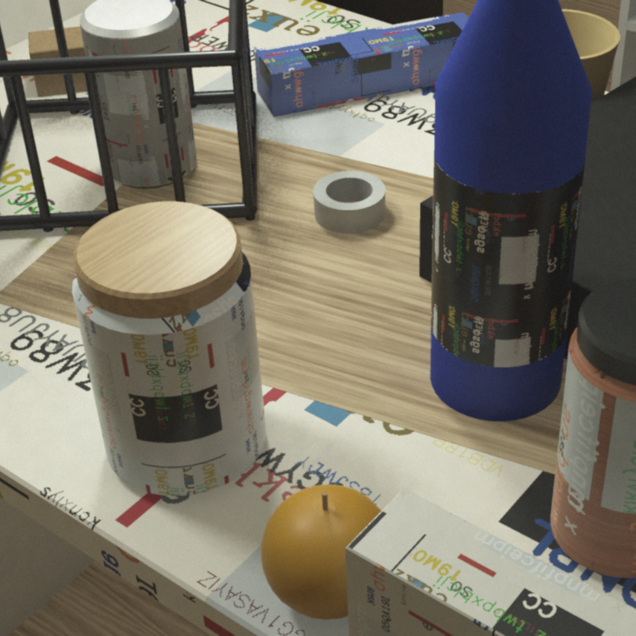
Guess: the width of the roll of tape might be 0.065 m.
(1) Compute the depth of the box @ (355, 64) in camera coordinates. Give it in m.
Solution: ~0.958 m.
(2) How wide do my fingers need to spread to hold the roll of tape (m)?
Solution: ~0.048 m.
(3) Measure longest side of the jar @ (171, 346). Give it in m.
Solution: ~0.151 m.
